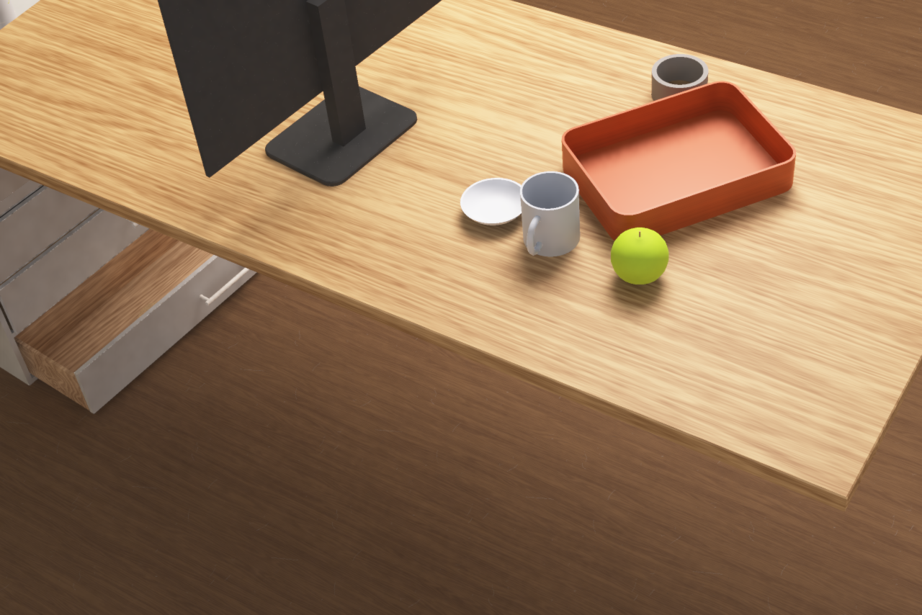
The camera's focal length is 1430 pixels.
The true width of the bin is 0.32 m.
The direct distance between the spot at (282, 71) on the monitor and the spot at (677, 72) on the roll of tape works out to 0.67 m.
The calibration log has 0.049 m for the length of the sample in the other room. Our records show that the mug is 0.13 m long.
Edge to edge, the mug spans 0.09 m.
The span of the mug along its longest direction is 0.13 m.
